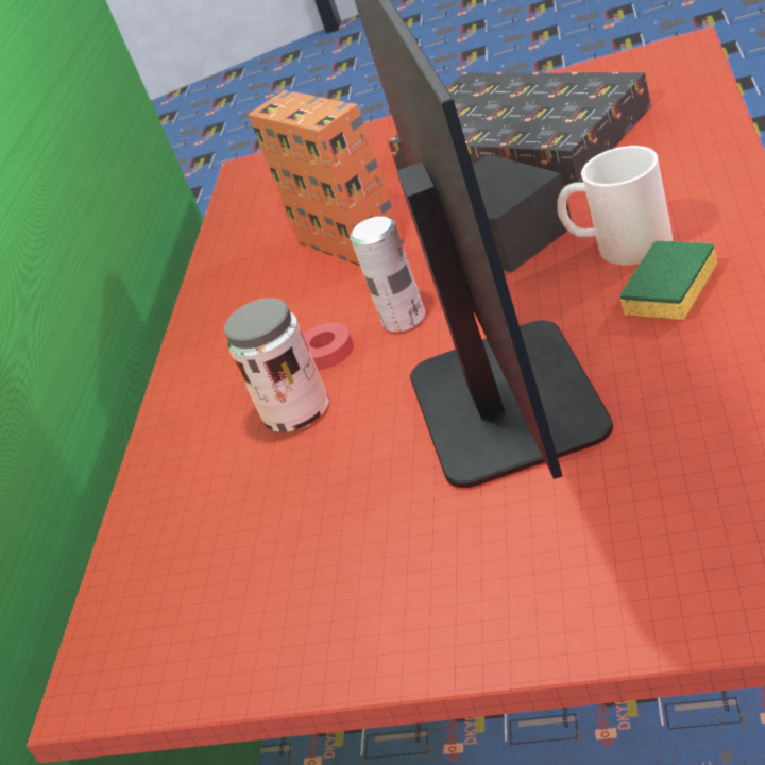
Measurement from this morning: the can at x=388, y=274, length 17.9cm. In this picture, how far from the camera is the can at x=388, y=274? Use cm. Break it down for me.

Real size ≈ 17.9 cm (as stated)
Edges: (368, 219), (407, 330)
Size in the image = √((407 − 368)² + (330 − 219)²) = 118 px
Focal length ≈ 1190 px
Depth = focal length × real size ÷ size in the image = 1190 × 17.9 ÷ 118 = 180.5 cm
